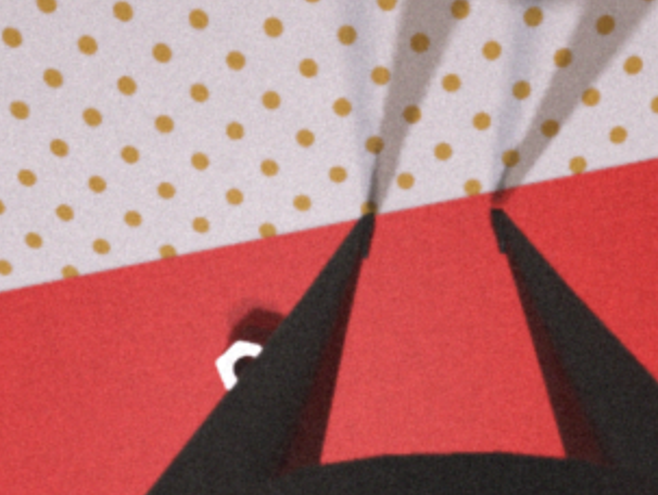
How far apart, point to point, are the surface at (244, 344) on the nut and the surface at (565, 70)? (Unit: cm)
13.6 cm
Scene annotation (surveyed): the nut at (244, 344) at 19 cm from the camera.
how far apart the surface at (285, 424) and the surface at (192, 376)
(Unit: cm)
14.1 cm
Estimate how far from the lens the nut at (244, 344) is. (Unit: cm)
19 cm
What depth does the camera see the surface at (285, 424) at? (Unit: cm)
7.9 cm
